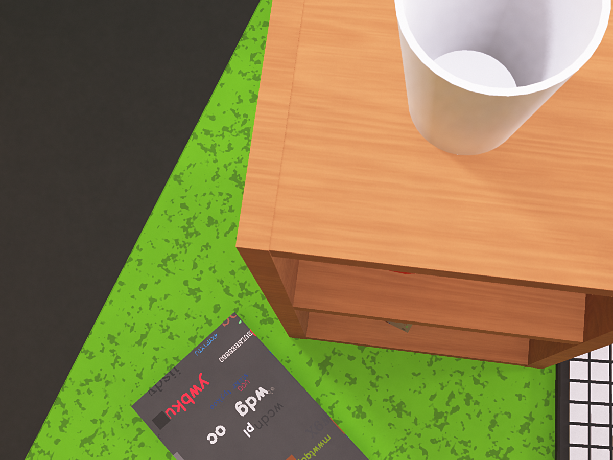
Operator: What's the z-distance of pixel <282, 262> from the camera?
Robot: approximately 52 cm
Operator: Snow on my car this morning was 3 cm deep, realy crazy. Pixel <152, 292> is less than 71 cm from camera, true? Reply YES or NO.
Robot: NO
